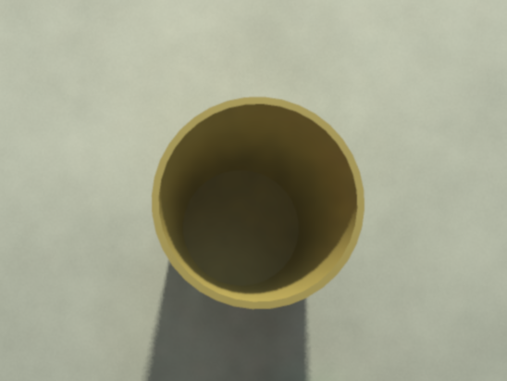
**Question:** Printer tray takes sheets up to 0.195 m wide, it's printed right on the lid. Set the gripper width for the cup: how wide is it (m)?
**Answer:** 0.087 m.

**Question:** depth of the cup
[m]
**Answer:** 0.772 m.

